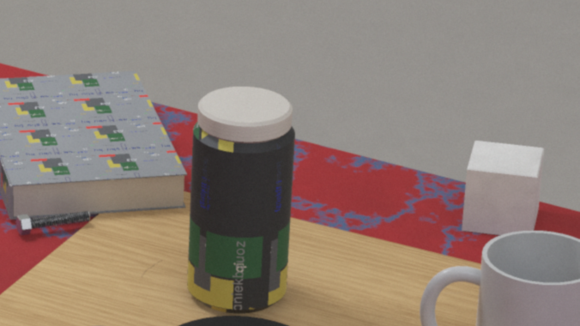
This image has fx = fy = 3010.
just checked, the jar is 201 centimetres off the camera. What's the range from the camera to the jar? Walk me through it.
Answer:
Depth ≈ 201.0 cm (from the question)
So the depth is 201.0 cm.
